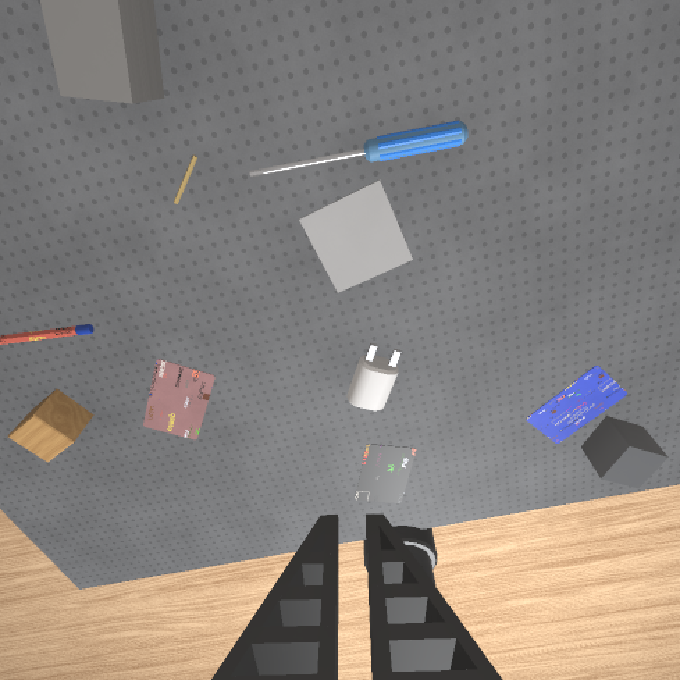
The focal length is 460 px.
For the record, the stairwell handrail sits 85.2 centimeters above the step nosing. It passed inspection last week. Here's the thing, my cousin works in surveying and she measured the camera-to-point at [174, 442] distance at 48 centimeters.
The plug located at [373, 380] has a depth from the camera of 40.8 centimeters.
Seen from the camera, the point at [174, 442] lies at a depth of 48 centimeters.
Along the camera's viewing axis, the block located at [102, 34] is 26 centimeters out.
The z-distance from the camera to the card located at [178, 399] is 45.1 centimeters.
